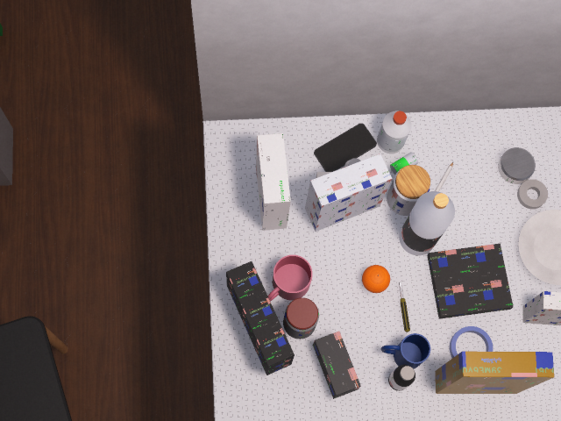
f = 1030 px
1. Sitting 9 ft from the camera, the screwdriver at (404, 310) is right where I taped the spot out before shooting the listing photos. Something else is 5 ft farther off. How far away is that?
14 ft.
